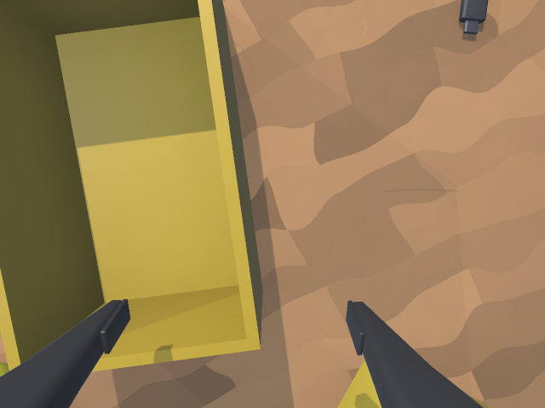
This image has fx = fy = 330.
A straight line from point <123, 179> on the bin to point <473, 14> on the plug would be 9 inches long.
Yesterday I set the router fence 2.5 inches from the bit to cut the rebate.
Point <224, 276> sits 8.1 inches from the camera.
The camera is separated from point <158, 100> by 7.7 inches.
